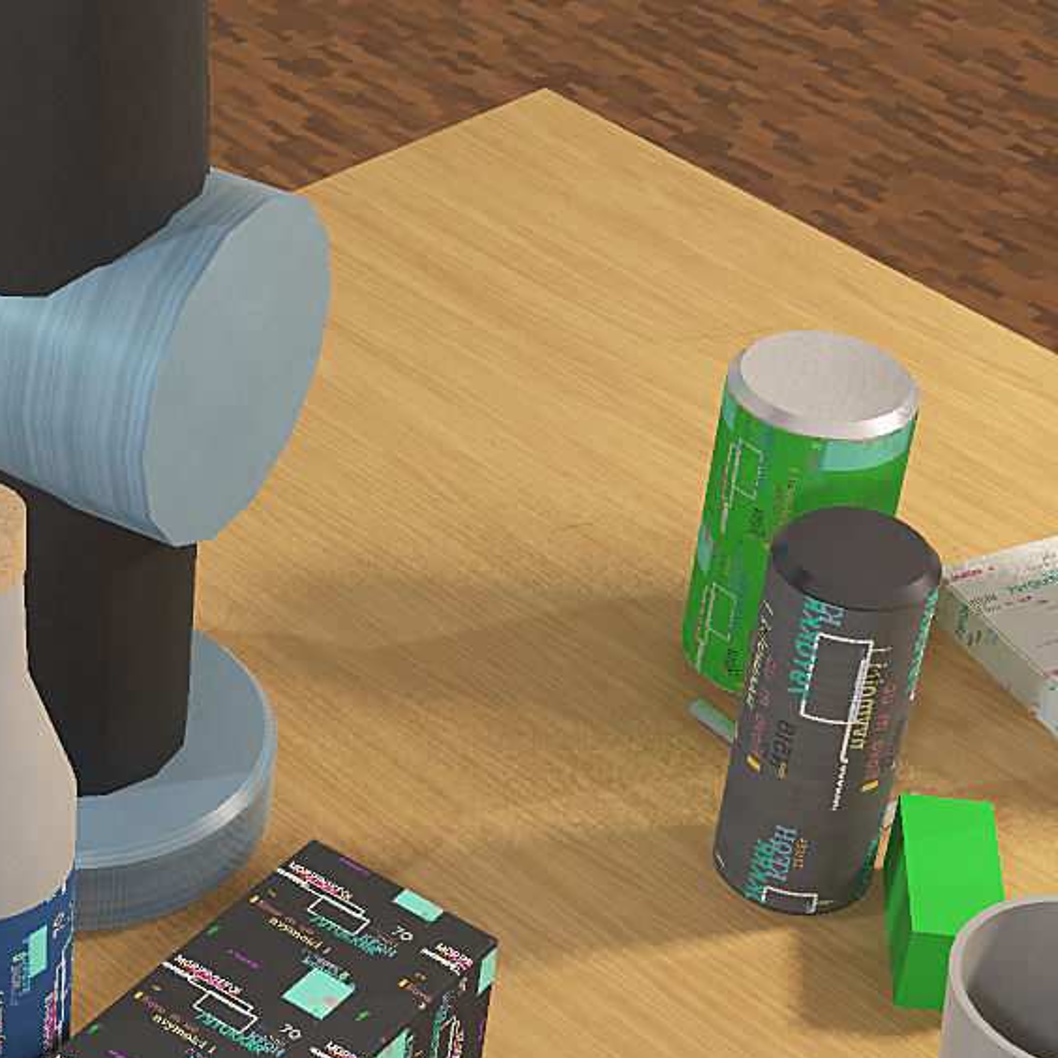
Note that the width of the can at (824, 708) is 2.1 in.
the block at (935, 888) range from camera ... 41.2 in
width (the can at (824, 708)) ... 2.1 in
